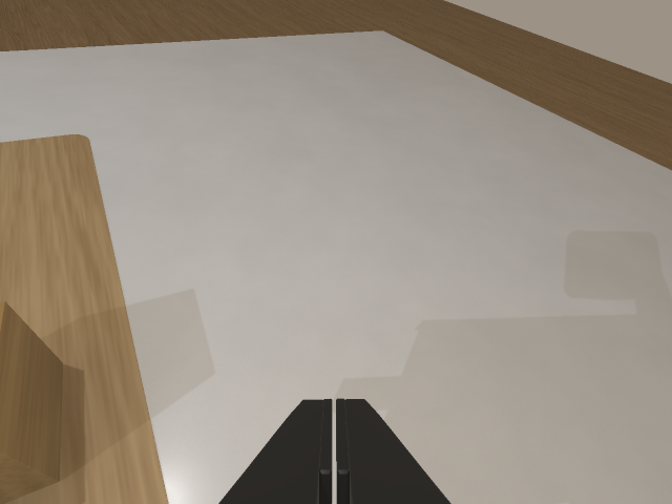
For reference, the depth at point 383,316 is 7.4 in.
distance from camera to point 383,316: 7.4 in
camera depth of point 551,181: 12.4 in
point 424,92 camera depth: 16.7 in
